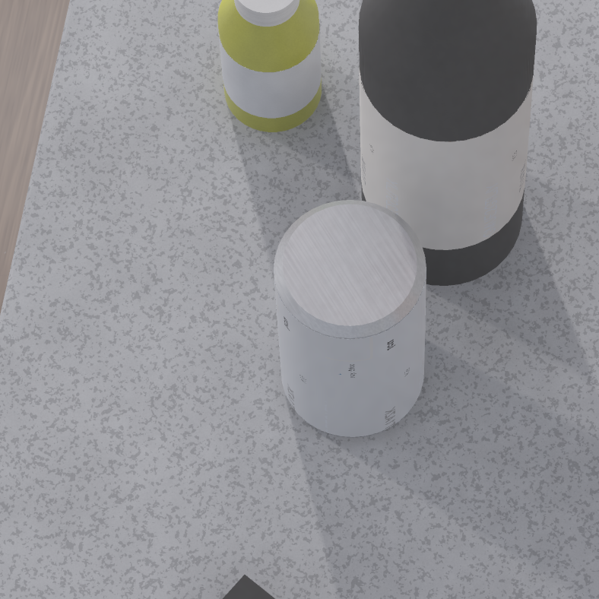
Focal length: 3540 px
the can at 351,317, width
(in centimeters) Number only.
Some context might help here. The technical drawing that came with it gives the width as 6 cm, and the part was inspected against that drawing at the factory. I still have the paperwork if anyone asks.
6
